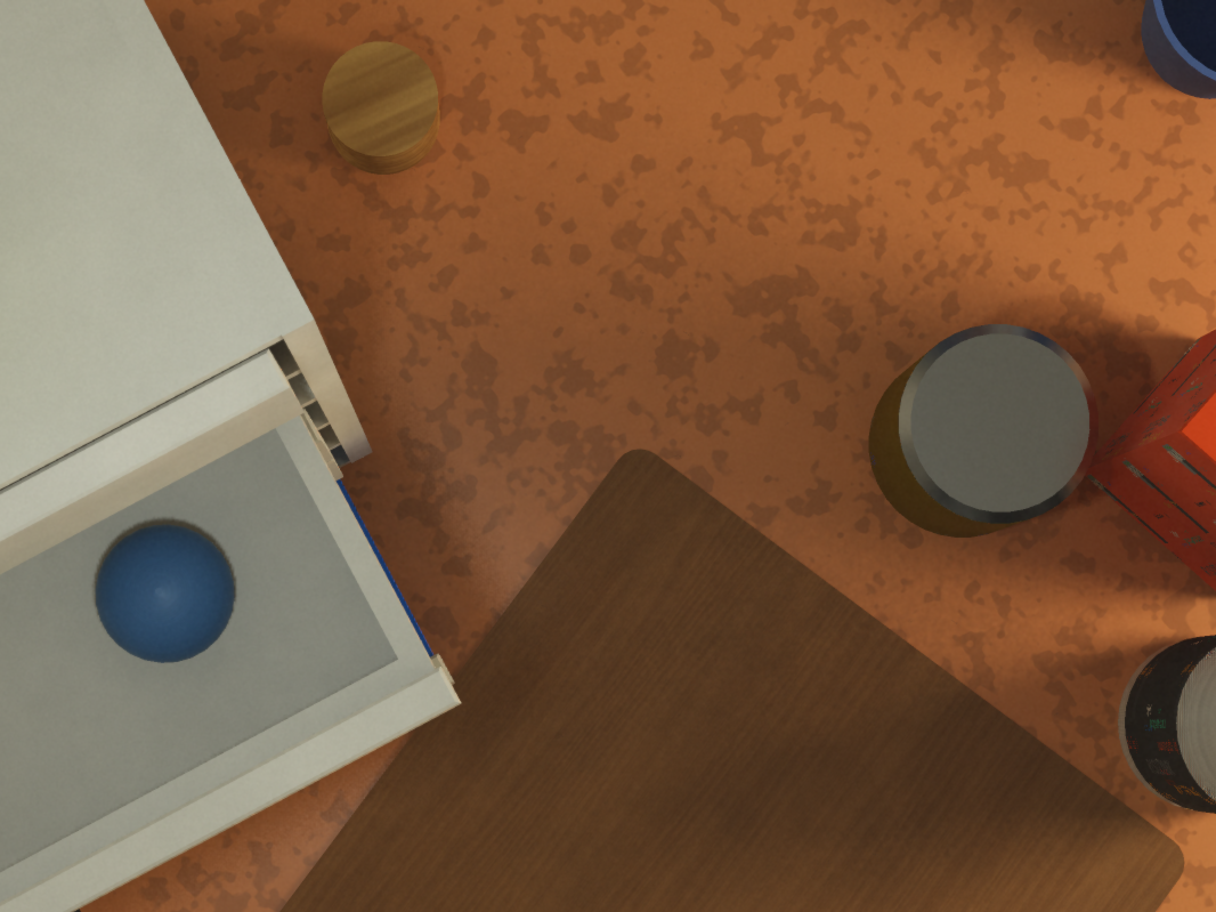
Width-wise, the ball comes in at 0.042 meters.
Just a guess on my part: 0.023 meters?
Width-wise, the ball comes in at 0.042 meters.
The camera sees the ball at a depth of 1.056 meters.
